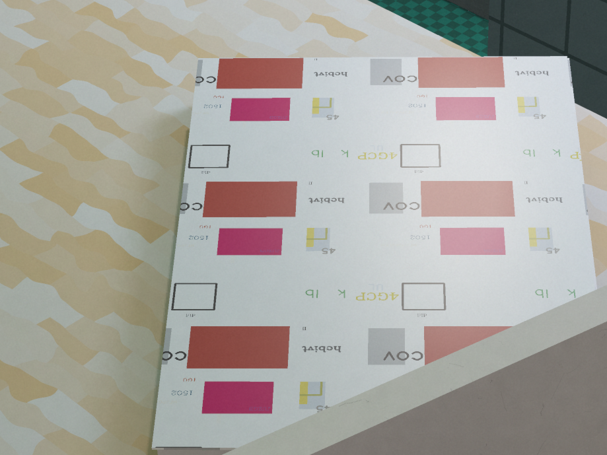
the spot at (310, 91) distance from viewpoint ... 33.7 in
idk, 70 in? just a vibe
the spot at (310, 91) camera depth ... 33.7 in
